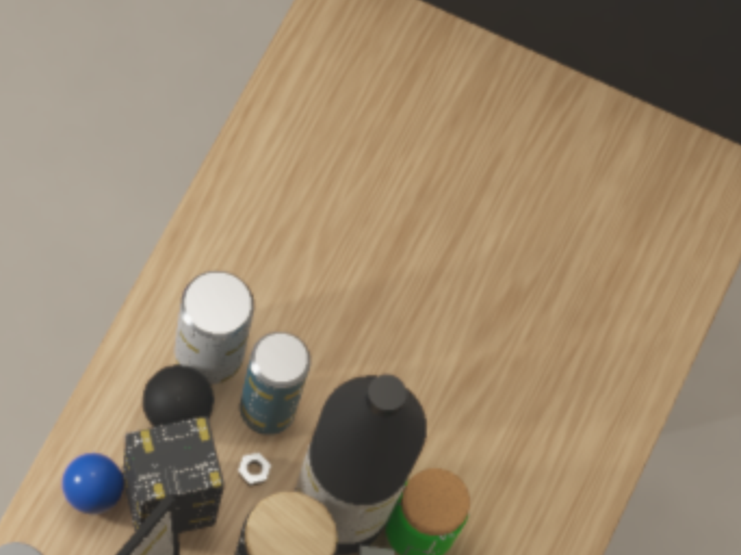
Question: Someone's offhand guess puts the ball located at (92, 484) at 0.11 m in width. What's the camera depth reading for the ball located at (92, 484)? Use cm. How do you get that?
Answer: True span ≈ 5.3 cm
Edges: (63, 483), (122, 483)
Span in the image = 122 - 63 = 59 px
Focal length ≈ 2030 px
Distance = focal length * true span / span in the image = 2030 * 5.3 / 59 = 182.4 cm
